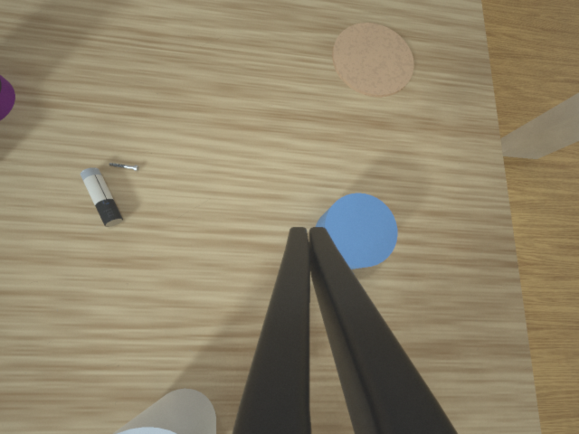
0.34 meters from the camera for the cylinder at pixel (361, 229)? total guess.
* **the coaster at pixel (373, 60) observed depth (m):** 0.312
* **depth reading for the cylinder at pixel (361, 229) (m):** 0.228
